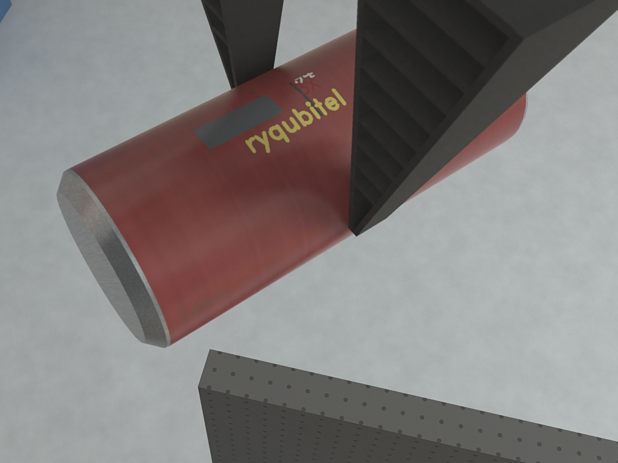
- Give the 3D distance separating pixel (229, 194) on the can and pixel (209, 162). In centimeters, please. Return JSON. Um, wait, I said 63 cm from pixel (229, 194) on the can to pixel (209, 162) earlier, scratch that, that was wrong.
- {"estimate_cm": 0.9}
